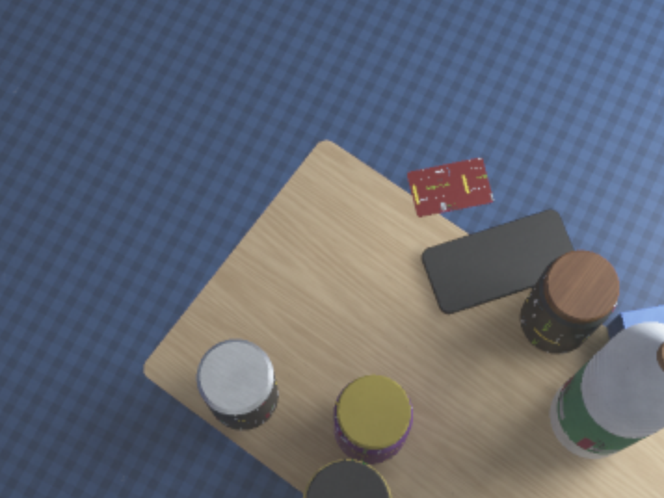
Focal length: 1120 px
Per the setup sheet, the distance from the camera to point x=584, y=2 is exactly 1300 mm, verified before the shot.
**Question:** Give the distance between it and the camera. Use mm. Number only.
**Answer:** 1300

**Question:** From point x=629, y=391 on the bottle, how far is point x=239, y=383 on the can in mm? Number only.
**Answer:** 360

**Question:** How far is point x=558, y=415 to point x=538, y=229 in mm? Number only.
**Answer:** 210

